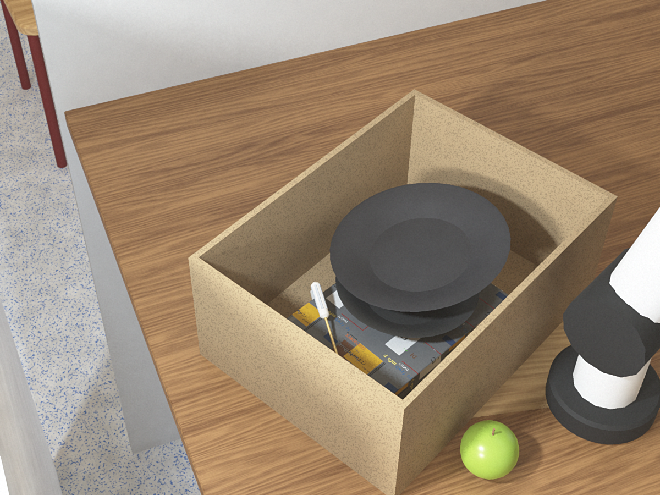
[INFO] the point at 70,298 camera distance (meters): 2.56
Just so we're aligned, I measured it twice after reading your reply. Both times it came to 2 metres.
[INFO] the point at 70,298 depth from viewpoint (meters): 2
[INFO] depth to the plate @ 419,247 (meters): 0.984
